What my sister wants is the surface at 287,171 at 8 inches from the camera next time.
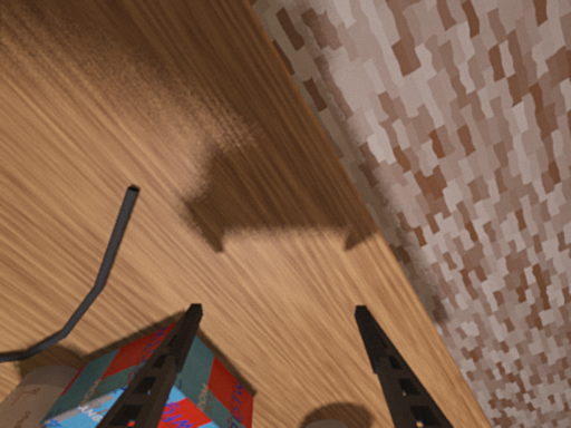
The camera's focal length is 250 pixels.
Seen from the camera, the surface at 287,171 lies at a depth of 6 inches.
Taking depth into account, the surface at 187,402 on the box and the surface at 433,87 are 40 inches apart.
